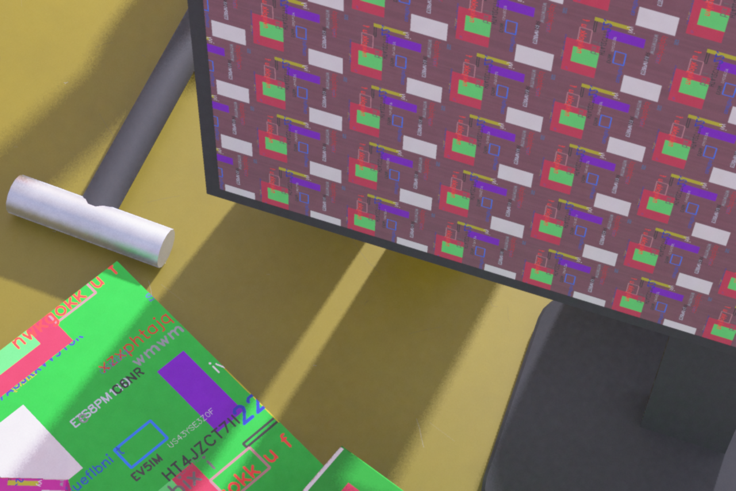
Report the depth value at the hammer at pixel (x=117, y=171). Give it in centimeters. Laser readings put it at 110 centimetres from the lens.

110

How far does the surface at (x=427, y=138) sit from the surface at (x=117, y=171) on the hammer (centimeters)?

29.4

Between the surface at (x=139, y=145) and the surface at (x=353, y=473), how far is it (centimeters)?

26.5

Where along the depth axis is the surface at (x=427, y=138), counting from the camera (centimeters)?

85.9

